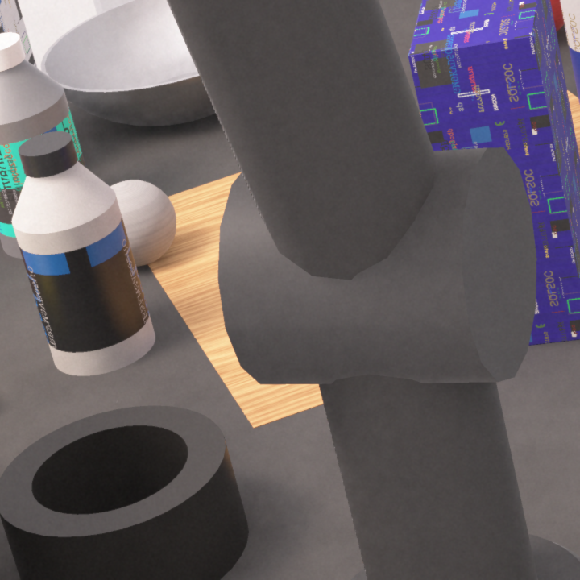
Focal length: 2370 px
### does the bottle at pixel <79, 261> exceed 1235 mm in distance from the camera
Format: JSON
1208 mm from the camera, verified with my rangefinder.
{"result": false}

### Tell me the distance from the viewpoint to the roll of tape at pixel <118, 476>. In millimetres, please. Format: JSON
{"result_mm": 1098}

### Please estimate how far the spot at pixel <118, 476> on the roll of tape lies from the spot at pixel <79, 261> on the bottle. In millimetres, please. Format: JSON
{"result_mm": 150}

